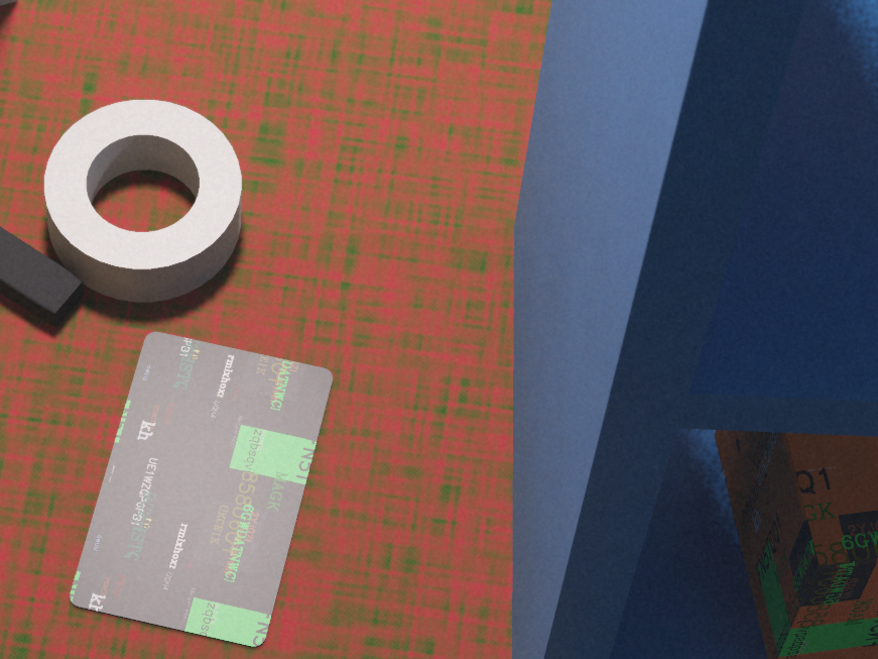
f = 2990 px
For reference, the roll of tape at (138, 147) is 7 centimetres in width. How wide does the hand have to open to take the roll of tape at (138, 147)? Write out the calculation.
Physical size = 7.0 cm (as stated)
So the width is 7.0 cm.
